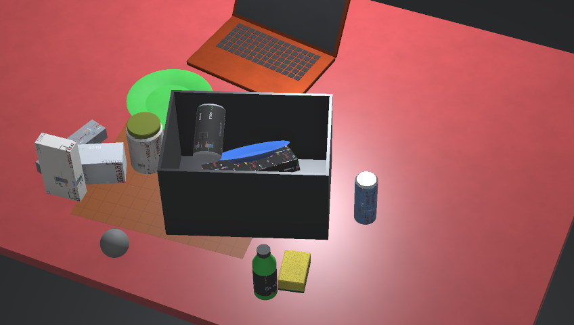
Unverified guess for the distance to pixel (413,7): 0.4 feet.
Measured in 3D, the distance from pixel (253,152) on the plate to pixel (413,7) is 6.4 feet.
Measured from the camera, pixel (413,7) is 15.6 feet away.
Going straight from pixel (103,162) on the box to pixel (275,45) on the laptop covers 2.1 feet.
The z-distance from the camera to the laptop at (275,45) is 11 feet.
